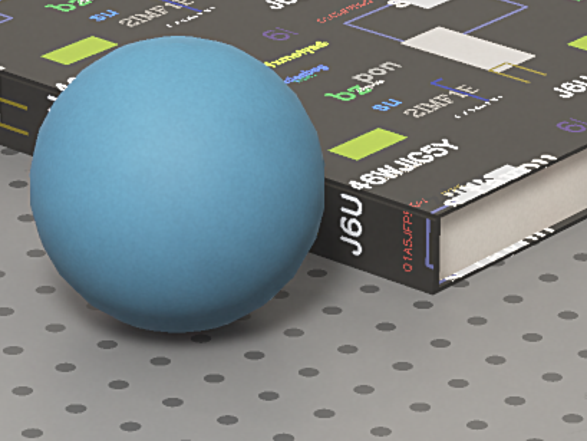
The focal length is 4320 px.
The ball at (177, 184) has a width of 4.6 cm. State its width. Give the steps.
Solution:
Actual size = 4.6 cm (as stated)
No estimate is needed, so the answer is 4.6 cm.
